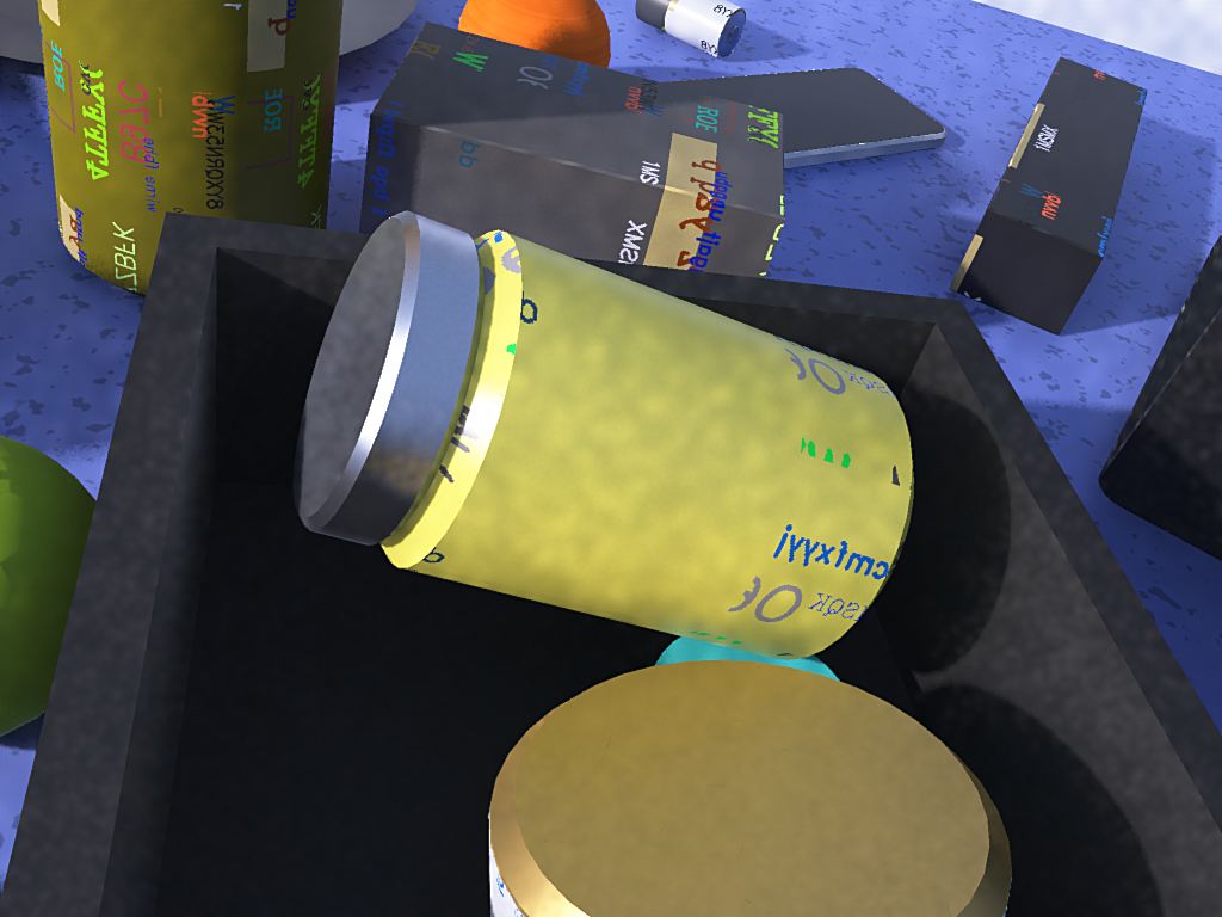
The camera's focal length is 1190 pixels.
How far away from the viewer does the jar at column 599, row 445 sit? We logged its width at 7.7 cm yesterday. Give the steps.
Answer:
Physical size ~ 7.7 cm (as stated)
Edges: (551, 603), (669, 295)
Size in pixels = sqrt((669 - 551)**2 + (603 - 295)**2) = 330 px
Distance from the camera = focal length * physical size / size in pixels = 1190 * 7.7 / 330 = 27.8 cm
